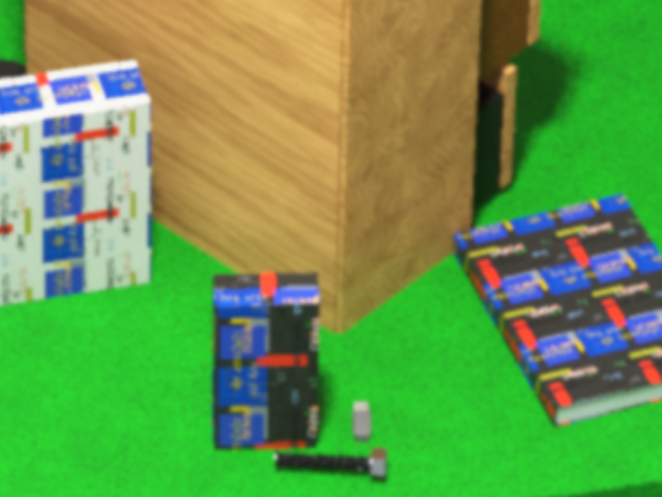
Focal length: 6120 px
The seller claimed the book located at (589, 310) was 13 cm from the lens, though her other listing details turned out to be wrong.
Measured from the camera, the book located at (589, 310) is 546 cm away.
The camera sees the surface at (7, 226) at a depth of 542 cm.
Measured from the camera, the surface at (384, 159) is 538 cm away.
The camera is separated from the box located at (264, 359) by 528 cm.
